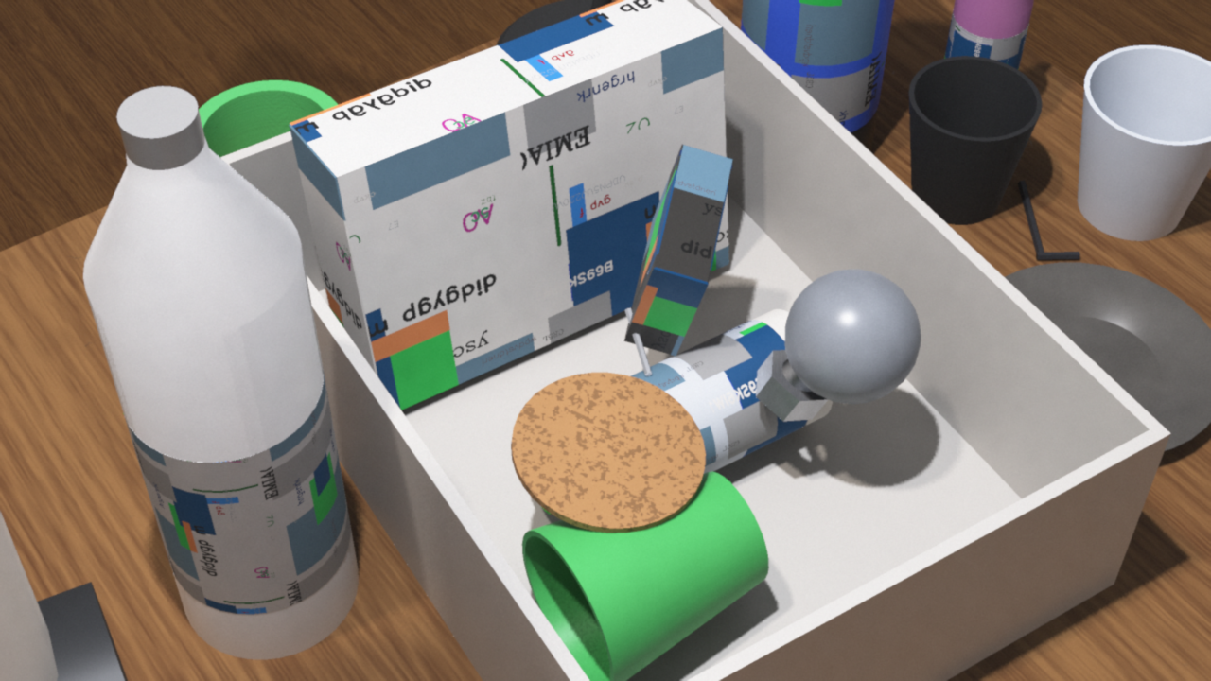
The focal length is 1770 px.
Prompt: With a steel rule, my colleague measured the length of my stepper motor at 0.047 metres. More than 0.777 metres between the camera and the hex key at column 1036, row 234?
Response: yes

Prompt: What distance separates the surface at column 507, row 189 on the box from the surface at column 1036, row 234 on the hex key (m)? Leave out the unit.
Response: 0.343

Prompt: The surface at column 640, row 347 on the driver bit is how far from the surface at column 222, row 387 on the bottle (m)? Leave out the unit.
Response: 0.258

